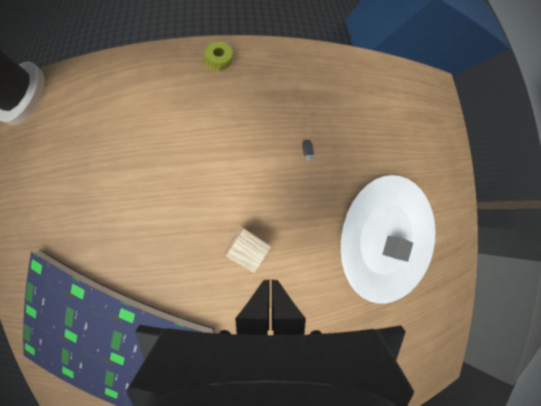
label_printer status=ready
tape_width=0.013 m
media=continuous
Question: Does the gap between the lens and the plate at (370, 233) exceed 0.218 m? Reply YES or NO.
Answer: YES.

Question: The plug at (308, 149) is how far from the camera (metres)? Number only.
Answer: 0.297

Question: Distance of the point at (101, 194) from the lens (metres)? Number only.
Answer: 0.243

